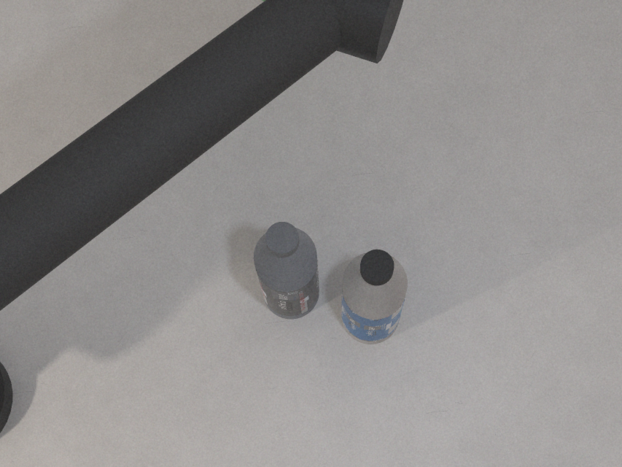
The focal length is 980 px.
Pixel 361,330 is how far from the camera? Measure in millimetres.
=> 986 mm
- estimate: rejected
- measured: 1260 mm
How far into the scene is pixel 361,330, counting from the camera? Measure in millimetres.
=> 1260 mm
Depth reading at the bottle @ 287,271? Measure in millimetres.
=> 1160 mm
